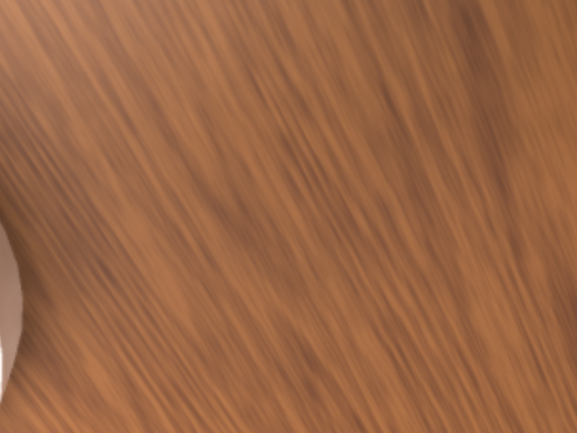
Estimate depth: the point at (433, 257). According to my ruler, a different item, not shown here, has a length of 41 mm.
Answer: It's 212 mm away.
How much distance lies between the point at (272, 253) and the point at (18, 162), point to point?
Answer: I get 57 mm.
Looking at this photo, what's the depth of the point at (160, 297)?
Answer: Roughly 211 mm from the viewpoint.
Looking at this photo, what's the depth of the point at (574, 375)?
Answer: Roughly 227 mm from the viewpoint.
